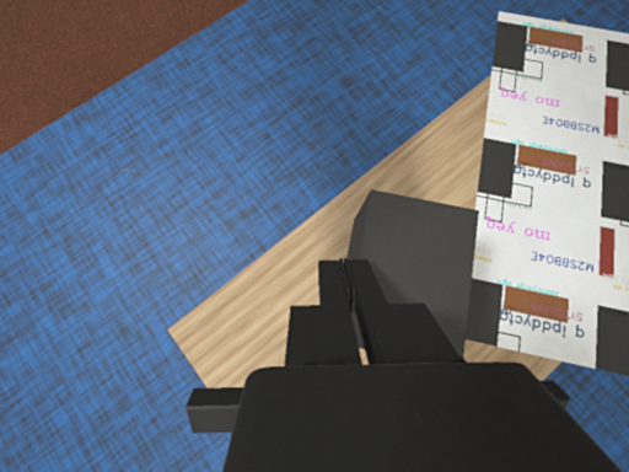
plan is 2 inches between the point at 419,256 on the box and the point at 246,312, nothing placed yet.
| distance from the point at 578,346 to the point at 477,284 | 3 inches |
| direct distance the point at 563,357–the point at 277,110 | 12 inches |
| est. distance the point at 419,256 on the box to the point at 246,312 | 5 inches |
